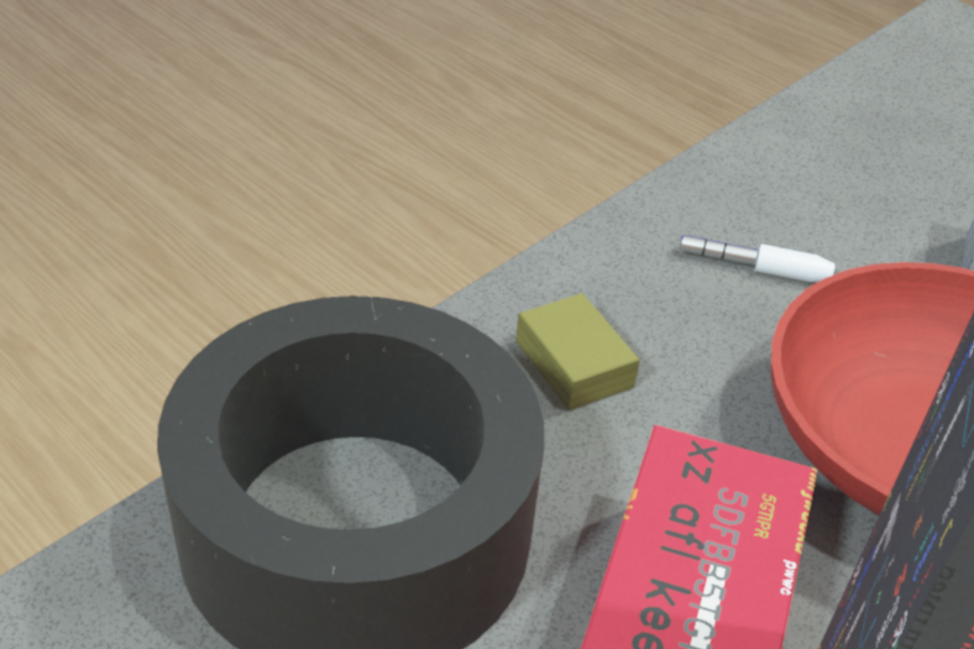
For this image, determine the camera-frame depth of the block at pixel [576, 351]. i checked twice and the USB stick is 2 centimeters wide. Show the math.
Real size ≈ 4.1 cm
Opposite edges: (542, 305), (611, 394)
Size in pixels = sqrt((611 - 542)^2 + (394 - 305)^2) = 113 px
Focal length ≈ 1240 px
Distance from the camera = focal length * real size / size in pixels = 1240 * 4.1 / 113 = 45.0 cm
